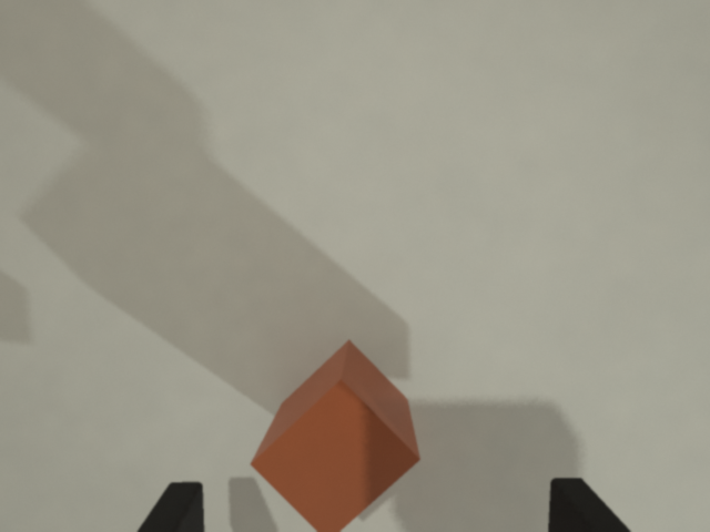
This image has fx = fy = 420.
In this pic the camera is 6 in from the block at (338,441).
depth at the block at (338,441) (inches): 6
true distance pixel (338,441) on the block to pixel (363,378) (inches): 1
